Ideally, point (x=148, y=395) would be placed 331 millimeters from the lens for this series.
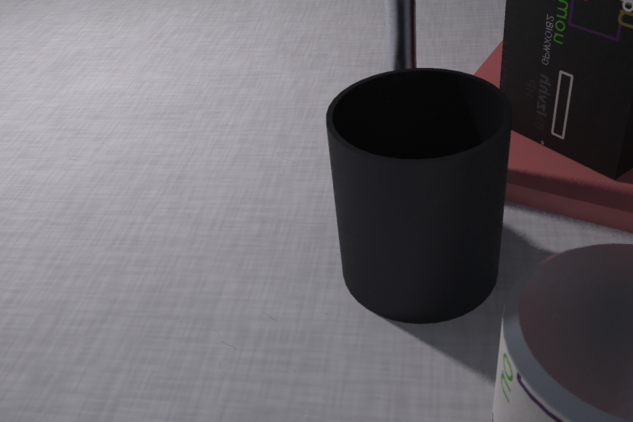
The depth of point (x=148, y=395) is 316 millimeters.
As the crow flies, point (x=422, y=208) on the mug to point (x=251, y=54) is 358 millimeters.
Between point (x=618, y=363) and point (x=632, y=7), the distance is 222 millimeters.
